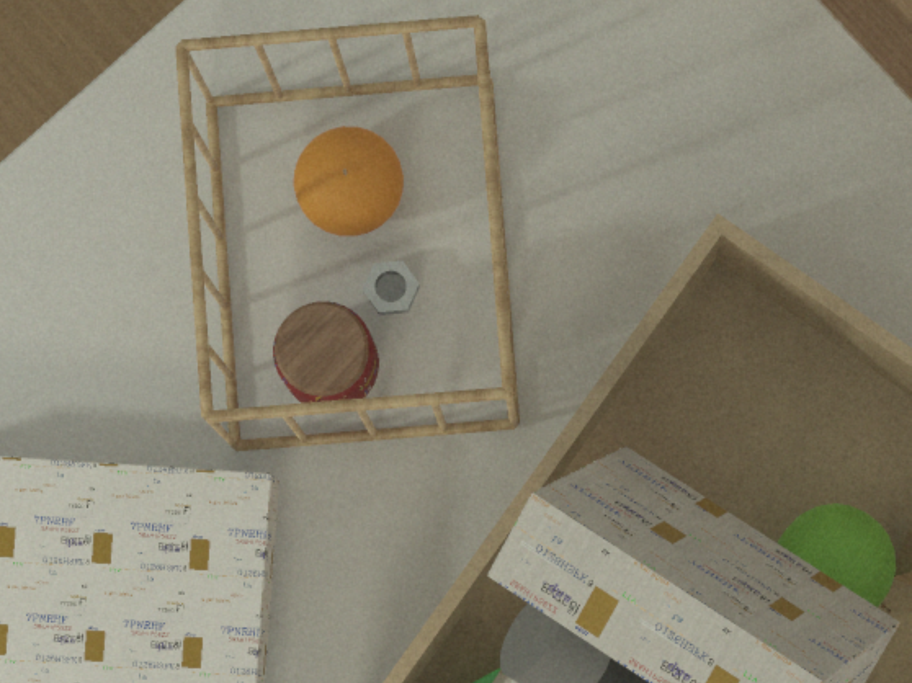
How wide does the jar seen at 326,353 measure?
approx. 0.06 meters

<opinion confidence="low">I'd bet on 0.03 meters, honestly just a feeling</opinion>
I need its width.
approx. 0.06 meters

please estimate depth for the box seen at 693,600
approx. 2.31 meters

